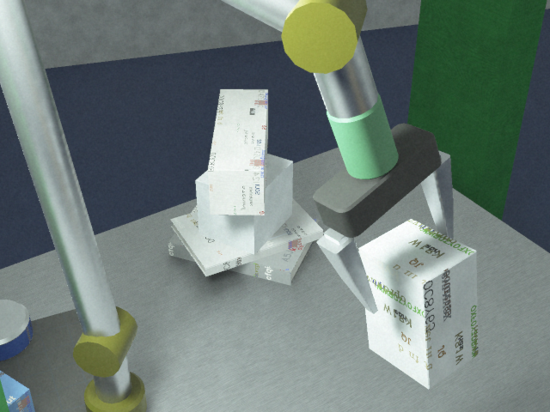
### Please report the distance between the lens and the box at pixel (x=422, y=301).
Roughly 69.4 cm

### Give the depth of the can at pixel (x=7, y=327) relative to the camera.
Roughly 99.9 cm

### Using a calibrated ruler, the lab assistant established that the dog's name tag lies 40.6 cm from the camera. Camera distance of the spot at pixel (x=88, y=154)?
Roughly 269.9 cm

